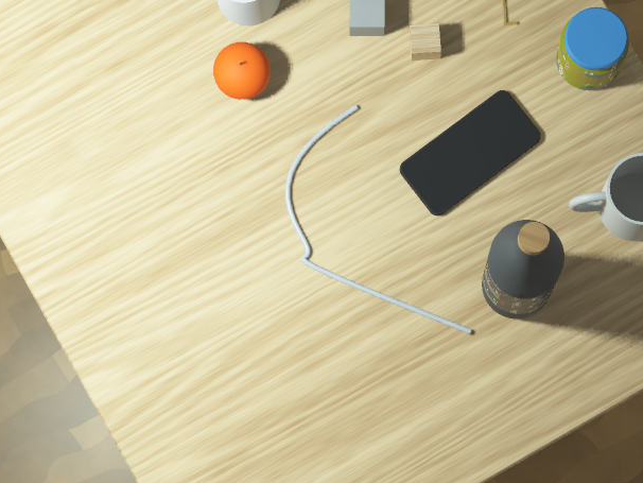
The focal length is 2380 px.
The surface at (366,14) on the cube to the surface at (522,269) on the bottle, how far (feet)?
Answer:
1.3 feet
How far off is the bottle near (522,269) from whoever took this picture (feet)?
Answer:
7.8 feet
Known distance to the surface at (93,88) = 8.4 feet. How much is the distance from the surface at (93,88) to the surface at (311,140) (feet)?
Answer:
0.8 feet
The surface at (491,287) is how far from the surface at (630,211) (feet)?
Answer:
0.7 feet
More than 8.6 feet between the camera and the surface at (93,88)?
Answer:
no
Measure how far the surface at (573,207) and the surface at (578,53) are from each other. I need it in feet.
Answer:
0.5 feet
